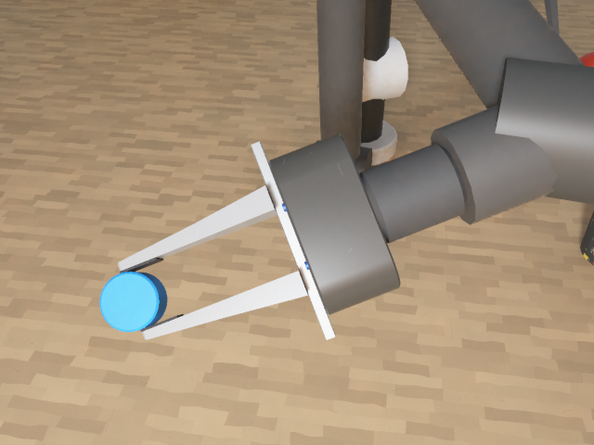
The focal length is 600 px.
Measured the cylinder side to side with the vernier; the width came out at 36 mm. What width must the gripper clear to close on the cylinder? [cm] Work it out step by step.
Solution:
True size = 3.6 cm (as stated)
There's nothing to calculate: the width is 3.6 cm.
